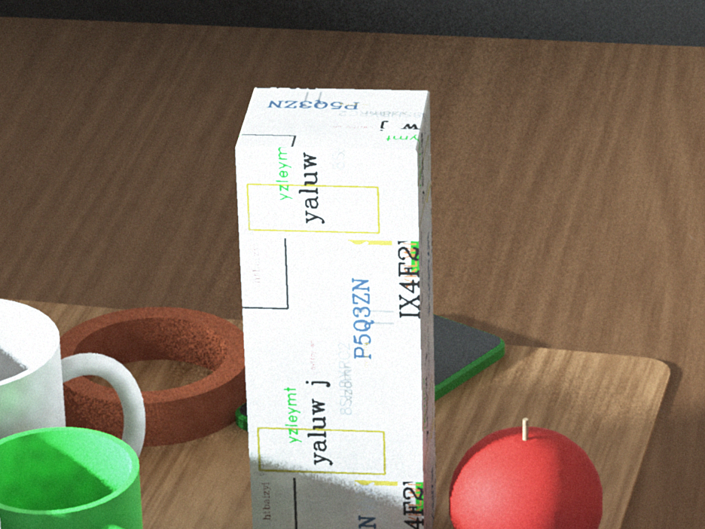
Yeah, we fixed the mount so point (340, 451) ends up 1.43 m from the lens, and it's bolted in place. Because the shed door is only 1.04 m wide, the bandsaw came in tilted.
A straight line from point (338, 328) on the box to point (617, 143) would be 0.47 m long.
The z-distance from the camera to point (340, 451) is 1.43 m.
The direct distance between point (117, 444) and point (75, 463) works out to 0.03 m.
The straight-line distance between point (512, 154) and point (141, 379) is 0.31 m.
